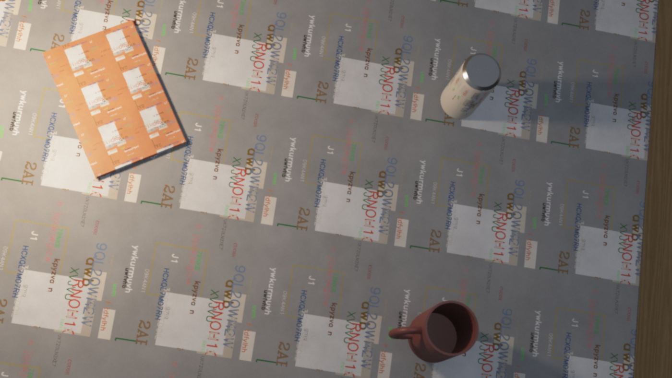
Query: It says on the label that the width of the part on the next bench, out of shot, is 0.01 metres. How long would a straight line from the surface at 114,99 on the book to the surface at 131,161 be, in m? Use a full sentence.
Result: The distance from the surface at 114,99 on the book to the surface at 131,161 is 0.09 metres.
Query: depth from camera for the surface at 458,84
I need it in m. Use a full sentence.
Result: Along the camera's viewing axis, the surface at 458,84 is 1.48 metres out.
